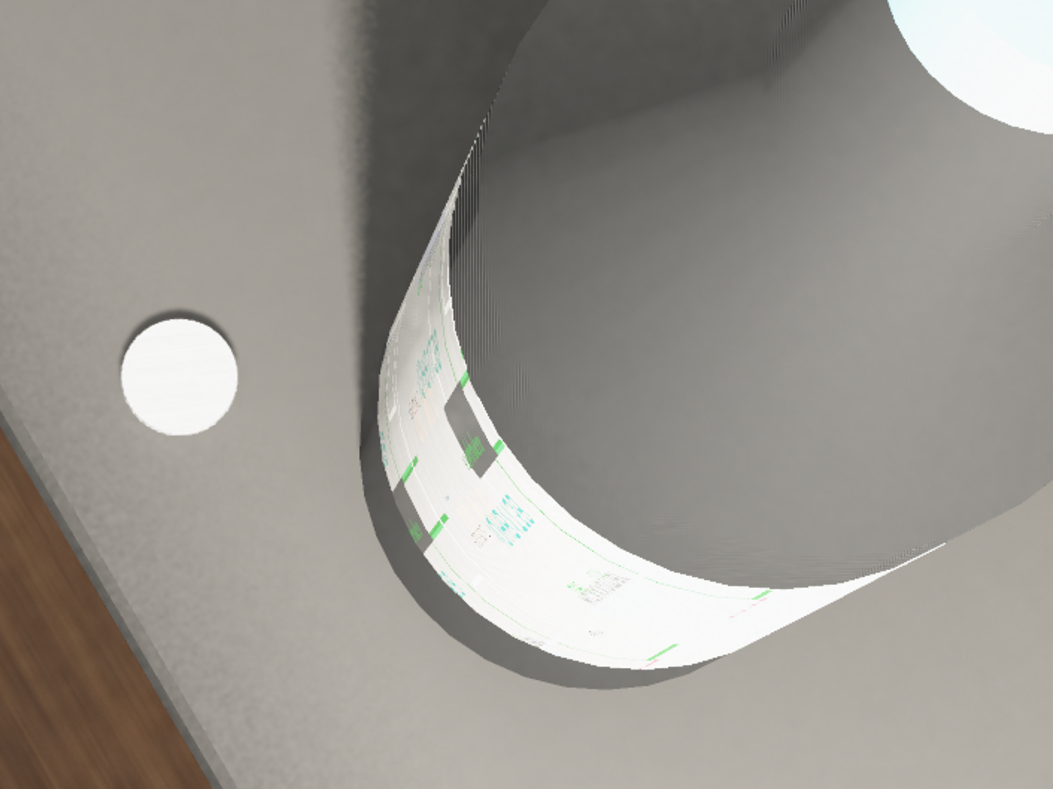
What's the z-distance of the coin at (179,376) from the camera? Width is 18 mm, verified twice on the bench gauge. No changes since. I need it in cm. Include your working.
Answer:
Actual span ≈ 1.8 cm (given)
Opposite edges: (121, 377), (237, 377)
Span in the image = 237 − 121 = 116 px
Focal length ≈ 3570 px
Depth = focal length × actual span ÷ span in the image = 3570 × 1.8 ÷ 116 = 55.4 cm
